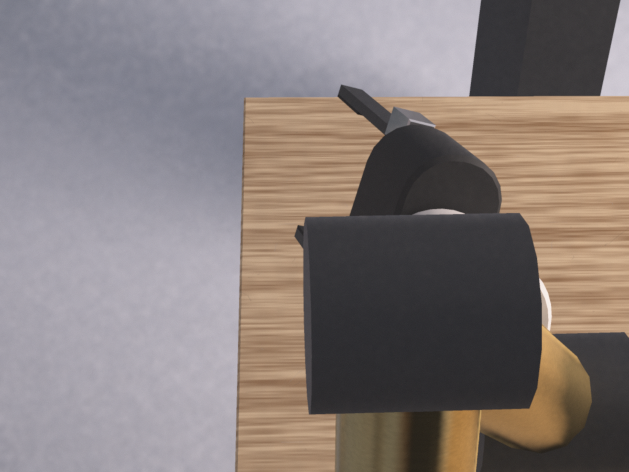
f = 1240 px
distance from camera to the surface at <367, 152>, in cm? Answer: About 114.8 cm.
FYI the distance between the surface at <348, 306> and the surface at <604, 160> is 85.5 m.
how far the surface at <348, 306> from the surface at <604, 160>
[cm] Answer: That 85.5 m doesn't fit this picture. I'd estimate 85.5 cm.
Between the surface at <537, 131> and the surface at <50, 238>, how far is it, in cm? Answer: I'd say 113.4 cm.
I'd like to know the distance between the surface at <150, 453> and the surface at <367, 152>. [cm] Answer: Straight line: 78.3 cm.
